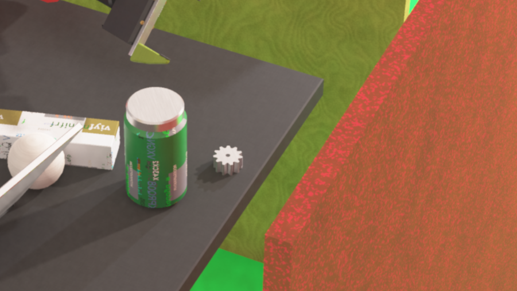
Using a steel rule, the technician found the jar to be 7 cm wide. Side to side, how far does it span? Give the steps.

Real size = 7.0 cm, as given
There's nothing to calculate: the width is 7.0 cm.
